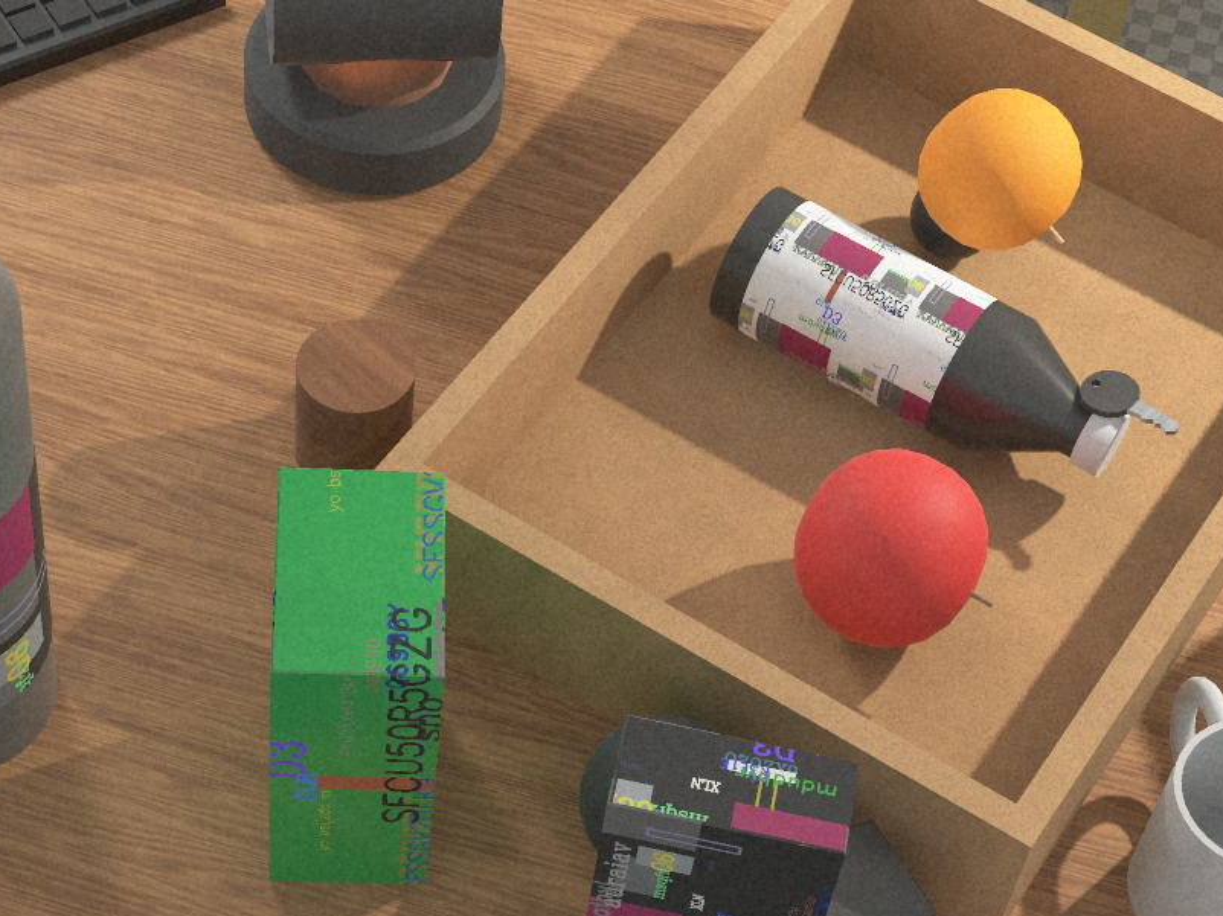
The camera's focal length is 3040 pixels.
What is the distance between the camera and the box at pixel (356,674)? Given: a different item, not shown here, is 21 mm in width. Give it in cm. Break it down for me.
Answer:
Real size ≈ 6.1 cm
Edge pixels: (270, 674), (442, 678)
Size in pixels = √((442 − 270)² + (678 − 674)²) = 172 px
Depth = focal length × real size ÷ size in pixels = 3040 × 6.1 ÷ 172 = 107.8 cm
